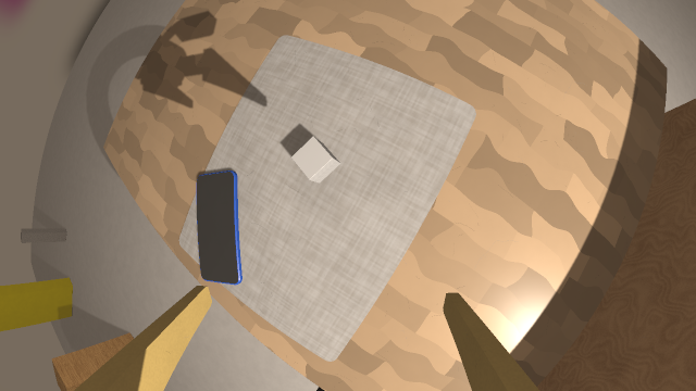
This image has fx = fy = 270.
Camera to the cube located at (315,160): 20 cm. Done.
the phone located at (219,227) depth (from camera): 24 cm.
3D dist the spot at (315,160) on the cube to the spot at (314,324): 14 cm.
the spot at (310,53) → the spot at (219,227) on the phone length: 19 cm.
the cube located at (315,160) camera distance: 20 cm.
